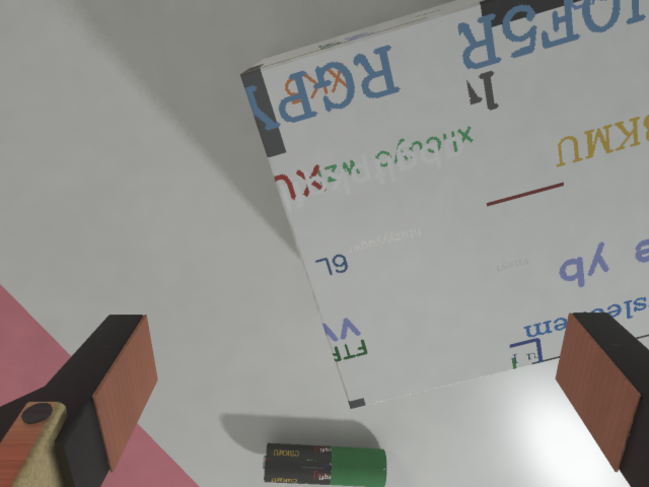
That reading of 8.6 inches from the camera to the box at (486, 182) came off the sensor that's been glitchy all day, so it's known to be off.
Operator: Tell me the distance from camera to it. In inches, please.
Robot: 6.1 inches
